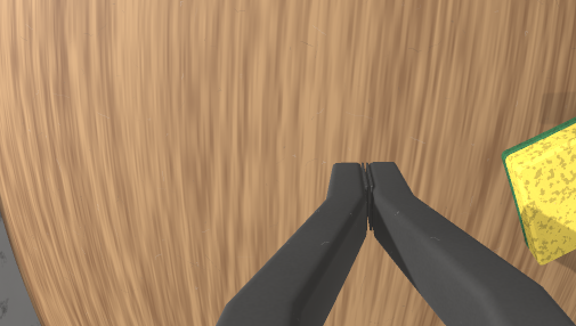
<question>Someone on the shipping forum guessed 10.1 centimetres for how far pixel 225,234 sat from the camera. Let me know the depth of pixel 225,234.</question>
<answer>24.5 centimetres</answer>
